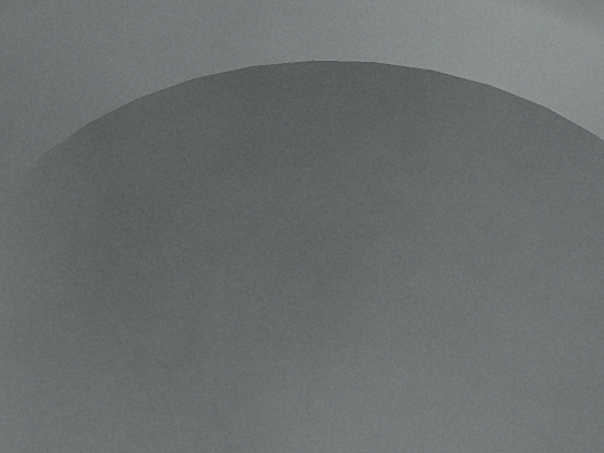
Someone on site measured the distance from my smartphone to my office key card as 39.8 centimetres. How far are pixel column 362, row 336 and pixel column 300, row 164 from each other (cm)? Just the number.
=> 5
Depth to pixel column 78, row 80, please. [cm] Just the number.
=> 44.3
